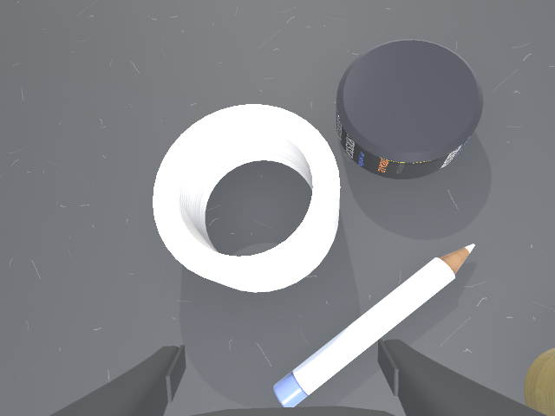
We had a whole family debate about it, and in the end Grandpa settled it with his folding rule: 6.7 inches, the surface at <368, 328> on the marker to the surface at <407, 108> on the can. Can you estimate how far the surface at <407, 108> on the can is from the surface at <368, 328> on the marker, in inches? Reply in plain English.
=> Straight line: 6.7 inches.
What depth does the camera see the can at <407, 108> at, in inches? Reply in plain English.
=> Depth: 11.7 inches.
